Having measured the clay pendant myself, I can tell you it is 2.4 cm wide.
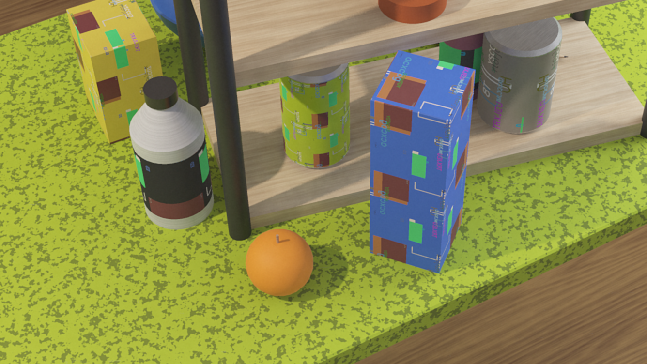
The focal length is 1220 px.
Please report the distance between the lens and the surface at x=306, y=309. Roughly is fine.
110 cm

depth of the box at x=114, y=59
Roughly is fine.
117 cm

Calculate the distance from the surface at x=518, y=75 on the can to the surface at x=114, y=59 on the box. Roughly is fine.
39 cm

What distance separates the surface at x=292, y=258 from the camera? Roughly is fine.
107 cm

